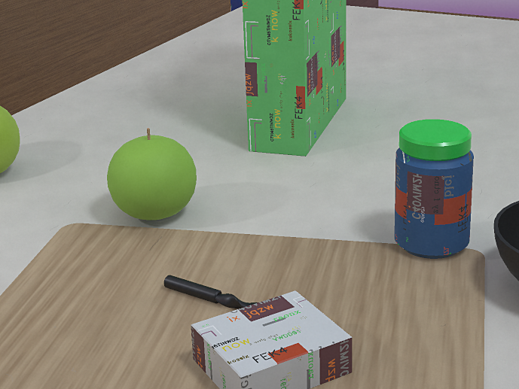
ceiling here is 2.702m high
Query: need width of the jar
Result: ~0.059m.
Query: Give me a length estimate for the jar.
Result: ~0.11m.
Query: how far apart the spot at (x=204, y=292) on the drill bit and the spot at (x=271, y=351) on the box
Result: ~0.122m.
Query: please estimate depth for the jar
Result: ~0.755m.
